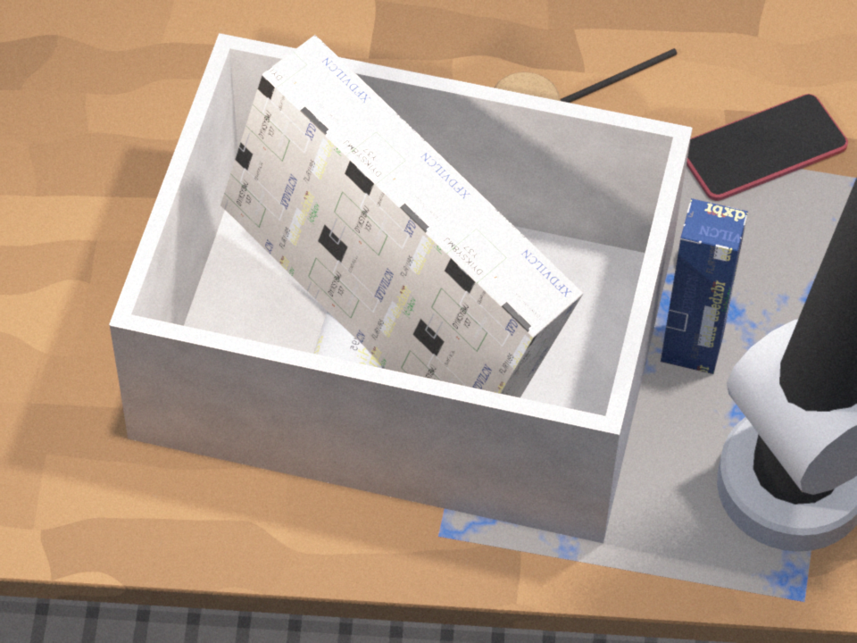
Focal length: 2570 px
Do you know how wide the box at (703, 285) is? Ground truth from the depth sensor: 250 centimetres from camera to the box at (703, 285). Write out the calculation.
Distance ≈ 250.0 cm (given)
Edge pixels: (673, 280), (731, 292)
Apparent size = √((731 − 673)² + (292 − 280)²) = 59 px
Real size = distance × apparent size / focal length = 250.0 × 59 / 2570 = 5.7 cm
